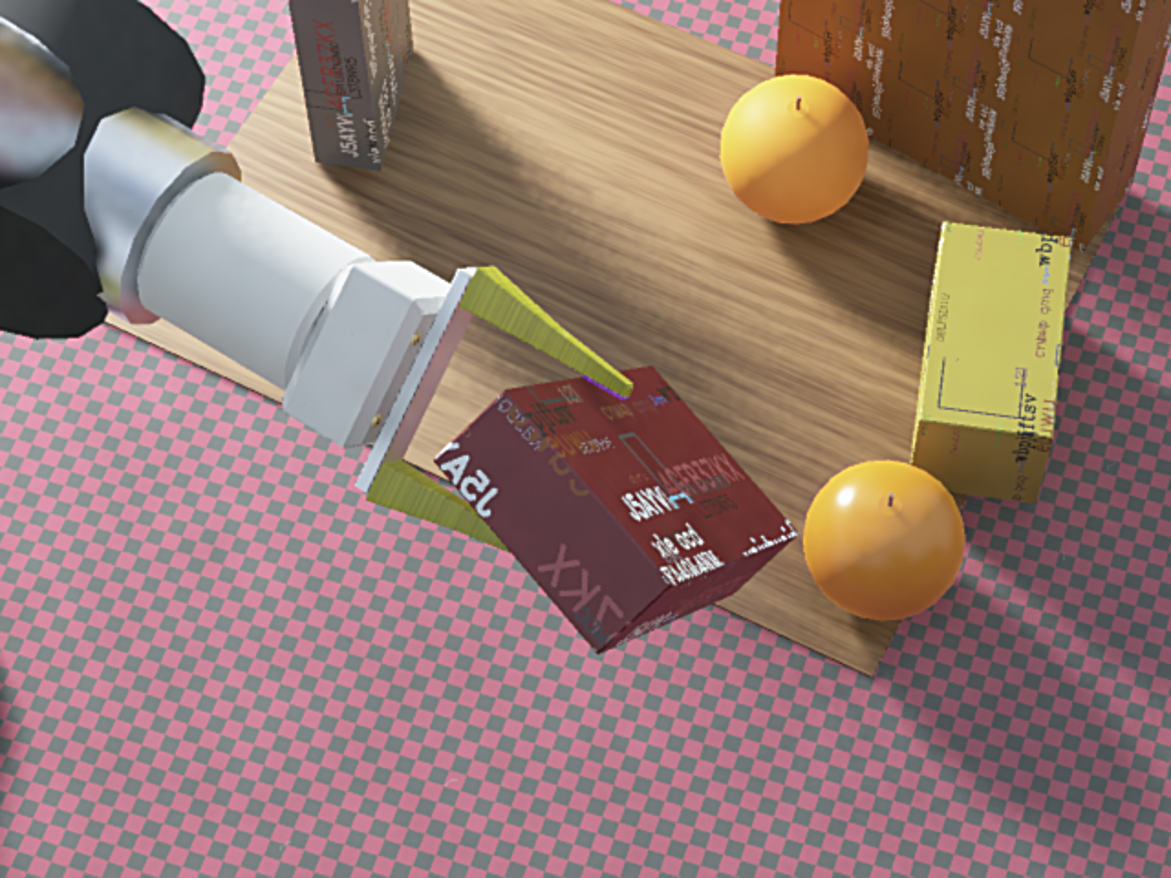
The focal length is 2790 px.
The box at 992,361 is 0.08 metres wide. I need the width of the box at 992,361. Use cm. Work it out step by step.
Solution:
Actual size = 8.0 cm, as given
There's nothing to calculate: the width is 8.0 cm.
